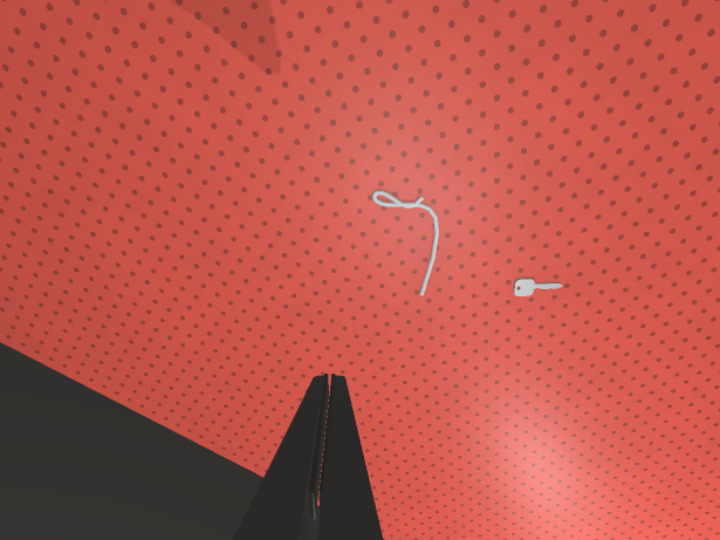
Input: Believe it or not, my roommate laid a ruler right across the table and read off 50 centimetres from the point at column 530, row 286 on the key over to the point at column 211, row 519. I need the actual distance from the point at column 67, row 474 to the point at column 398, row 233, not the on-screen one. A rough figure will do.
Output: 48 centimetres
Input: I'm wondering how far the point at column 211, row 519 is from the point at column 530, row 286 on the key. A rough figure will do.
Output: 50 centimetres
